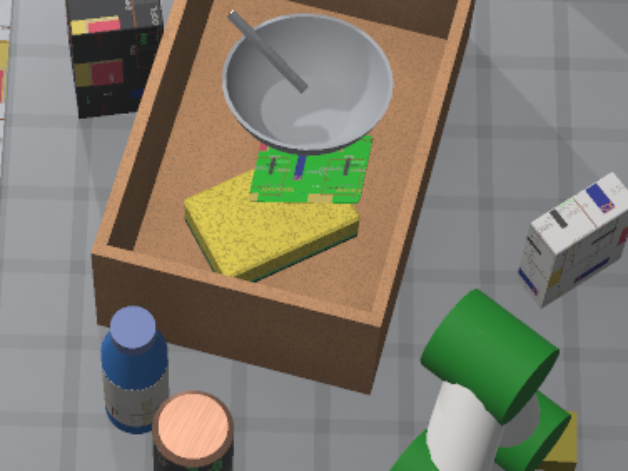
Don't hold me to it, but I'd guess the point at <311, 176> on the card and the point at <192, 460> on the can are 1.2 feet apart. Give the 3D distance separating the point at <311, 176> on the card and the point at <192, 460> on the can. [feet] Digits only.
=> 0.9
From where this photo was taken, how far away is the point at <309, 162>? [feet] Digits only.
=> 6.2
